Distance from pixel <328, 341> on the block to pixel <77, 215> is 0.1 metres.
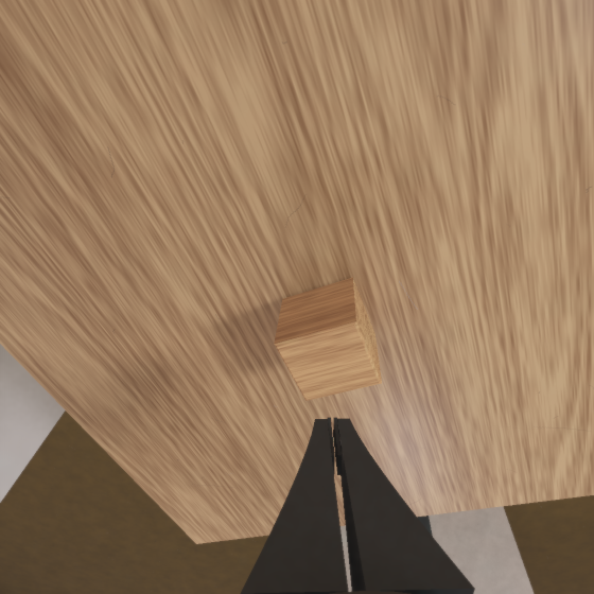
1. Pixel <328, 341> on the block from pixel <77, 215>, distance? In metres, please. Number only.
0.1
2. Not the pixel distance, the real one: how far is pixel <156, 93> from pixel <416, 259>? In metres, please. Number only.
0.1
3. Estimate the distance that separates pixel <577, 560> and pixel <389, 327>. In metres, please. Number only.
1.668
